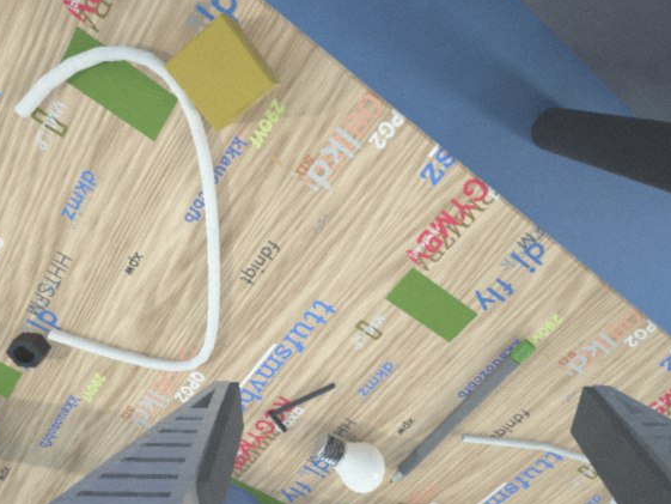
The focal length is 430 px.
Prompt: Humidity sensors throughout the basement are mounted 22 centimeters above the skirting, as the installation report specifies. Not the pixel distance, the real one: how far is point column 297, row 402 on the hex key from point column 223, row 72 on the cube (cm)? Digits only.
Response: 20.8

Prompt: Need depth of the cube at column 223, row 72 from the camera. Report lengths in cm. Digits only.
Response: 18.3

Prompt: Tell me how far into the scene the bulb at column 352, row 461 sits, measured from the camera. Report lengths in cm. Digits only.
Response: 28.2

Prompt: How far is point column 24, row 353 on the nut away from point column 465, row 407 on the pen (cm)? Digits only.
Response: 28.8

